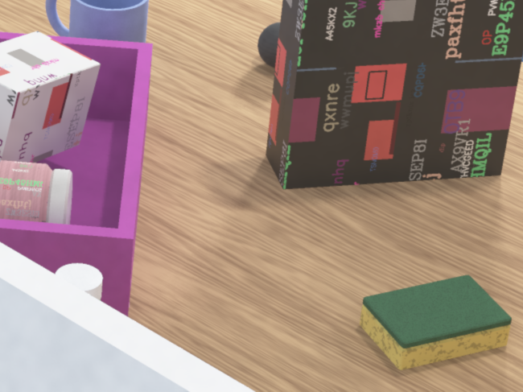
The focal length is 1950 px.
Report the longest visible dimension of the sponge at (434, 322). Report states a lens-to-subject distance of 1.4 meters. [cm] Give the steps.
Depth = 140.0 cm (given)
Endpoints: (370, 336), (501, 307)
Apparent size = sqrt((501 - 370)^2 + (336 - 307)^2) = 134 px
Actual size = depth * apparent size / focal length = 140.0 * 134 / 1950 = 9.6 cm
